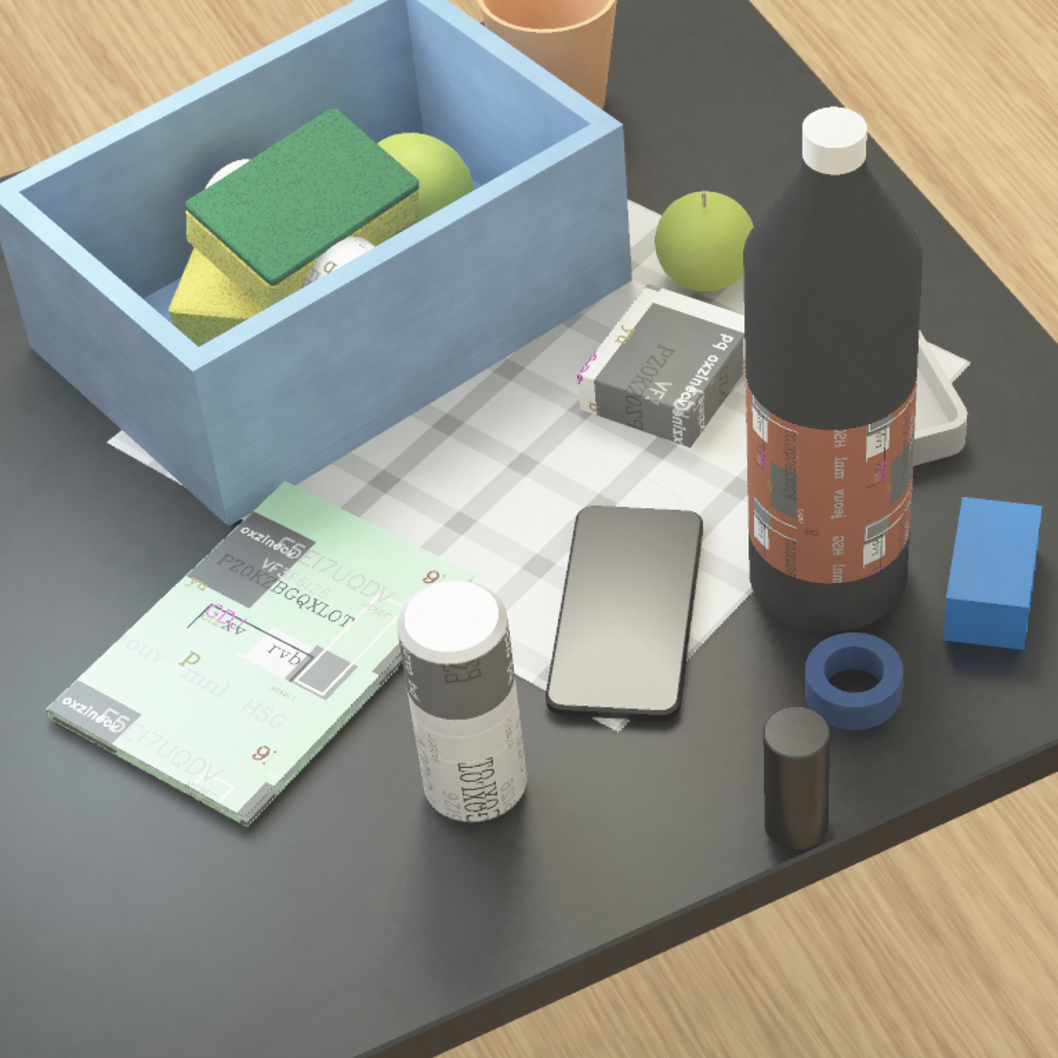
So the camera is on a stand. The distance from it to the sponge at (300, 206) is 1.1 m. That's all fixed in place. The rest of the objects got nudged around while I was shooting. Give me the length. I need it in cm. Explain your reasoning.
Depth ≈ 110.0 cm (from the question)
Edges: (215, 265), (389, 154)
Size in pixels = √((389 - 215)² + (265 - 154)²) = 206 px
Focal length ≈ 2720 px
Physical size = depth · size in pixels / focal length = 110.0 · 206 / 2720 = 8.3 cm
